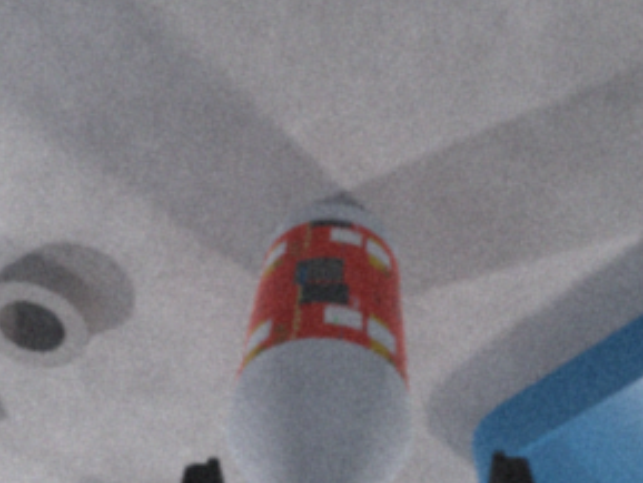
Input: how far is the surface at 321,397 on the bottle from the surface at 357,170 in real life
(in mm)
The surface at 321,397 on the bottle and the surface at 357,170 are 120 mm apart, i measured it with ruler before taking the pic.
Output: 120 mm
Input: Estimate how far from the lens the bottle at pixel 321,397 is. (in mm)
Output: 189 mm
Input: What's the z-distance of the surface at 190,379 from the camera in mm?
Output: 349 mm
